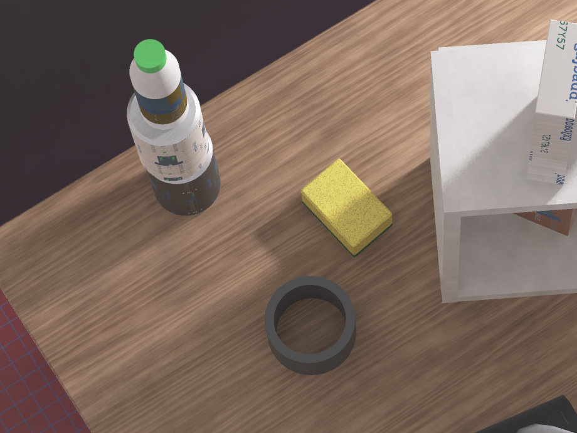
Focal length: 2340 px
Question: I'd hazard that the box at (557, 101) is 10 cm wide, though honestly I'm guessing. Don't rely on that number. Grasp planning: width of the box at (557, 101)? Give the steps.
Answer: Distance ~ 209.1 cm
Edge pixels: (536, 99), (576, 105)
Apparent size = sqrt((576 - 536)**2 + (105 - 99)**2) = 40 px
True size = distance * apparent size / focal length = 209.1 * 40 / 2340 = 3.6 cm
